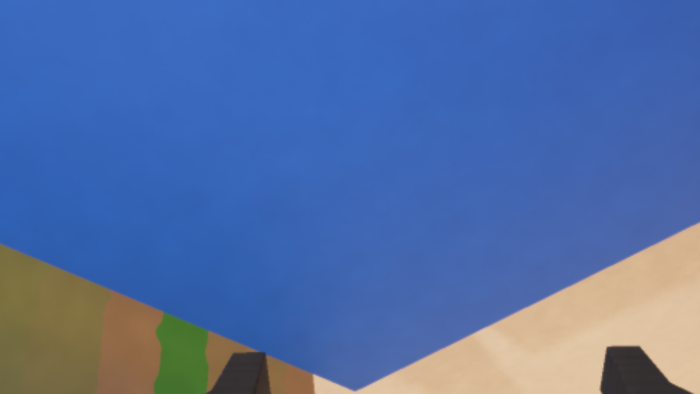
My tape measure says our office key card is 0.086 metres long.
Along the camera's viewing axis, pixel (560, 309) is 2.201 metres out.
